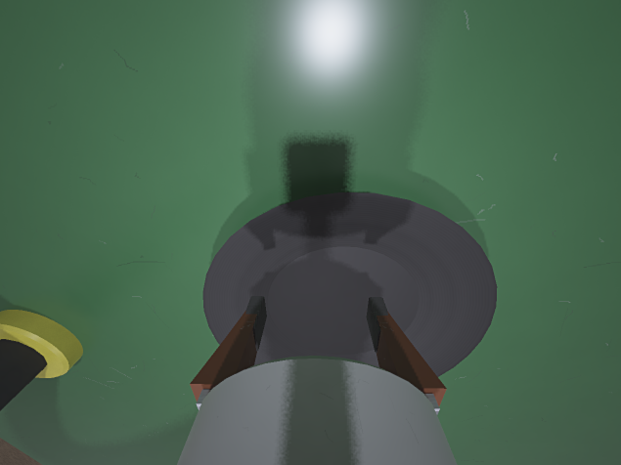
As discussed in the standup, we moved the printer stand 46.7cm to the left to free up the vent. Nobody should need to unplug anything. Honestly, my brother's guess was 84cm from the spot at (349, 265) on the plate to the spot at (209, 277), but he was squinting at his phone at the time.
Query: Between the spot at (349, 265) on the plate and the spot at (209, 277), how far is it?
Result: 10.6cm
